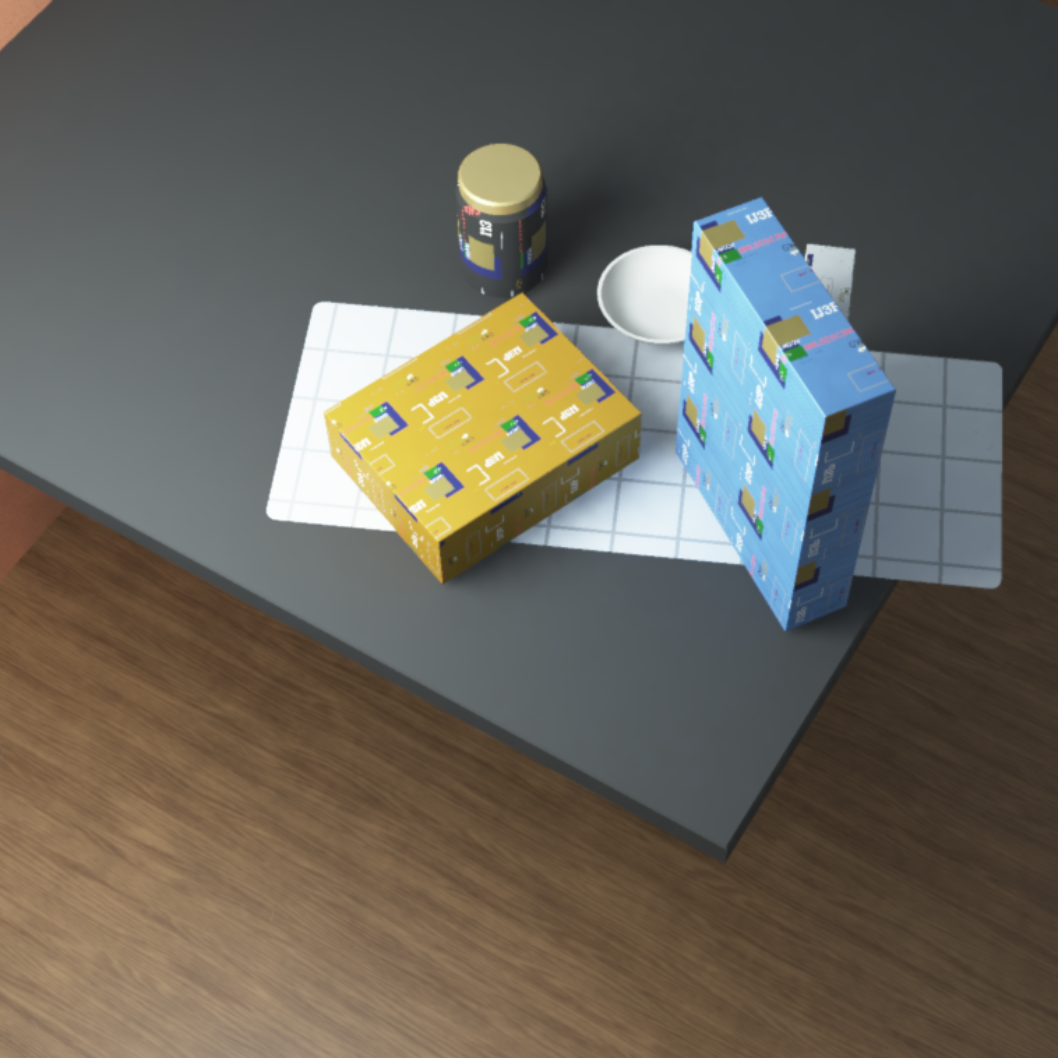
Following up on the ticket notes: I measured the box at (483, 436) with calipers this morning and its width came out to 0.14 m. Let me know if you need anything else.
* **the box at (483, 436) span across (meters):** 0.14
